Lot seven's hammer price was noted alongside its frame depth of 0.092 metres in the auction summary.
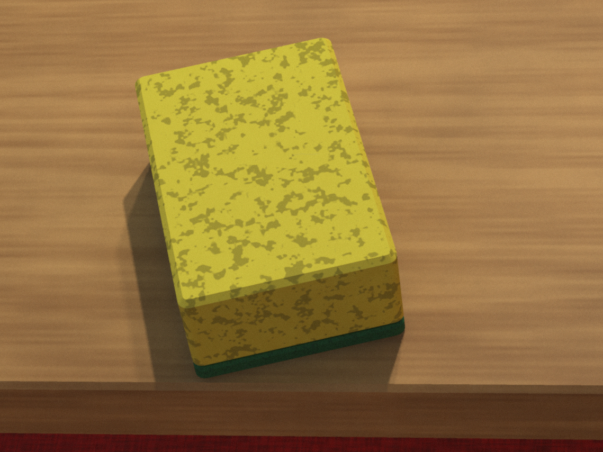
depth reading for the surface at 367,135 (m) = 0.686
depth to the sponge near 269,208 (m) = 0.612
